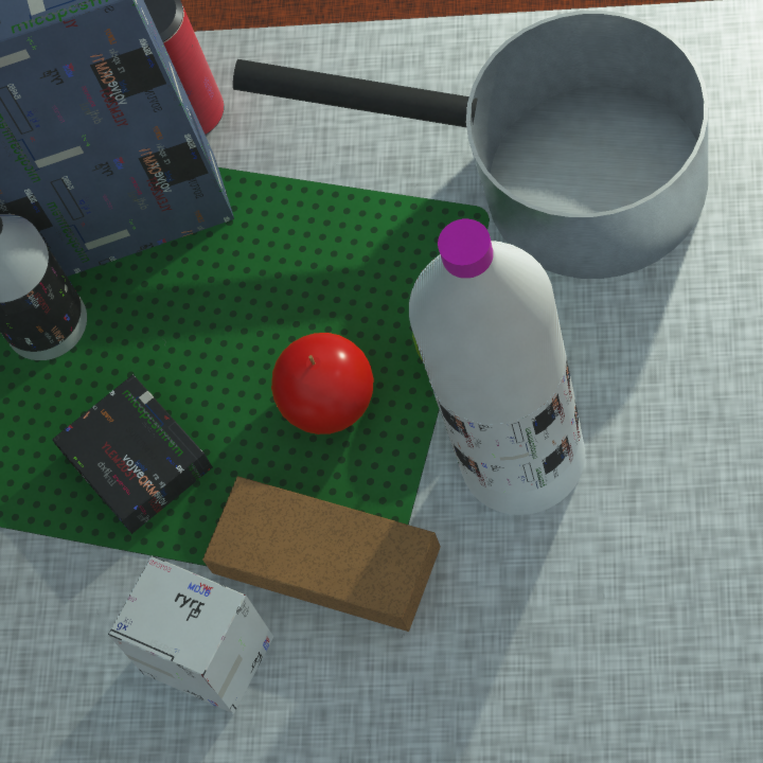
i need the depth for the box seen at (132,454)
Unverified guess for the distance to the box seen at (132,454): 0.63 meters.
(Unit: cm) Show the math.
Actual span ≈ 7.3 cm
Edge pixels: (92, 487), (172, 419)
Apparent span = √((172 − 92)² + (487 − 419)²) = 105 px
Focal length ≈ 2140 px
Distance = focal length × actual span / apparent span = 2140 × 7.3 / 105 = 148.8 cm
